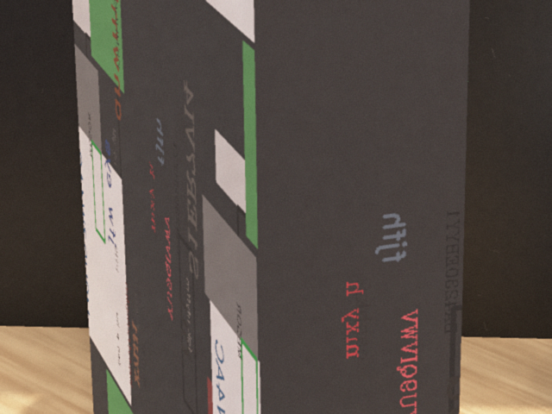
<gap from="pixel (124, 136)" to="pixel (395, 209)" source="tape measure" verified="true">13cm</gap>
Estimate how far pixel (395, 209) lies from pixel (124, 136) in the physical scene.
13cm
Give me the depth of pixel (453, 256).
47.7cm
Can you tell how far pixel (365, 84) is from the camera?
45.3cm
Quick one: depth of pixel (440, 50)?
45.6cm
